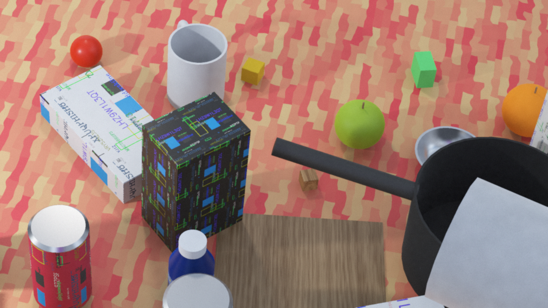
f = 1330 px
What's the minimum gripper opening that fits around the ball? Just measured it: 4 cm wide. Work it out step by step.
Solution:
True size ≈ 4.0 cm, as given
So the width is 4.0 cm.
